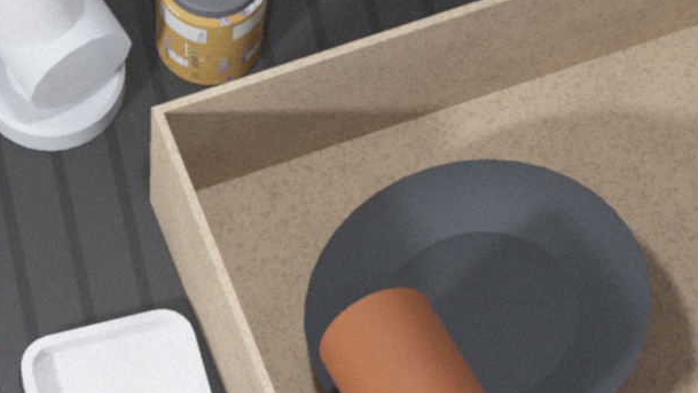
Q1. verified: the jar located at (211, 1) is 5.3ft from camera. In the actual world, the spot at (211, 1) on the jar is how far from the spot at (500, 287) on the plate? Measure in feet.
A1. 0.8ft

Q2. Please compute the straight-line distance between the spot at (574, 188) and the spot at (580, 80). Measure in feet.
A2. 0.4ft

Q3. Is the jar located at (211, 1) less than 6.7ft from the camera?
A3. yes

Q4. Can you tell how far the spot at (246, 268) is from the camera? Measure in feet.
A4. 5.4ft

